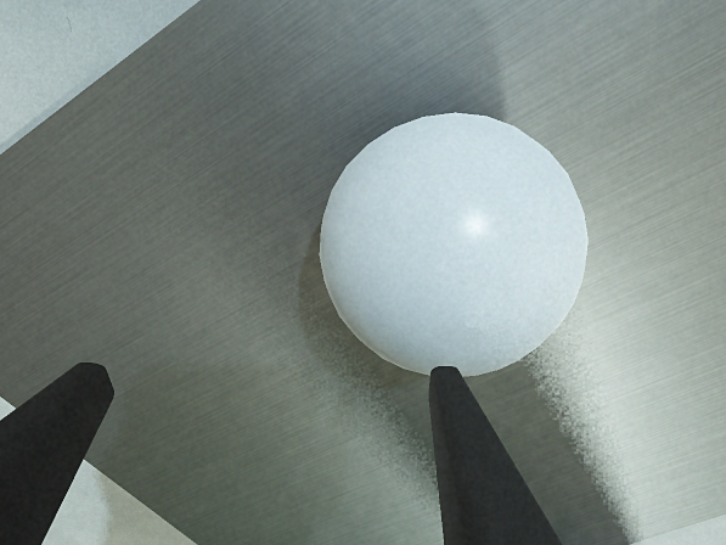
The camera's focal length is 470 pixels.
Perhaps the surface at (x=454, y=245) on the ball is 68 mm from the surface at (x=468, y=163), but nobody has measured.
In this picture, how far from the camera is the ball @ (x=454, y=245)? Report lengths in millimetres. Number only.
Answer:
91
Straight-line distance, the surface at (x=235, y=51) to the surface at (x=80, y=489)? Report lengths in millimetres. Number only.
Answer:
214
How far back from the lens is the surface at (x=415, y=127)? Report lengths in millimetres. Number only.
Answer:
106
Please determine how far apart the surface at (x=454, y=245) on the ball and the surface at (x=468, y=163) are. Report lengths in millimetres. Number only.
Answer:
17
